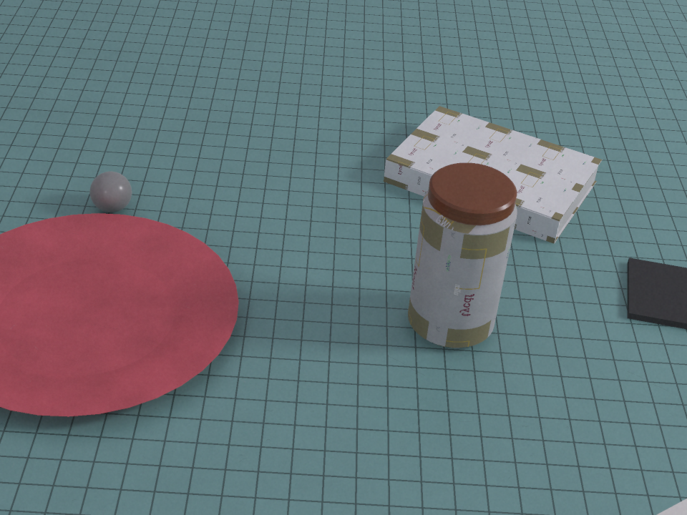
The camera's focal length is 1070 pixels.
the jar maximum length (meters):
0.158
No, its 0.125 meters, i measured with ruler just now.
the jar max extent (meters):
0.125
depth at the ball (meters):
0.807
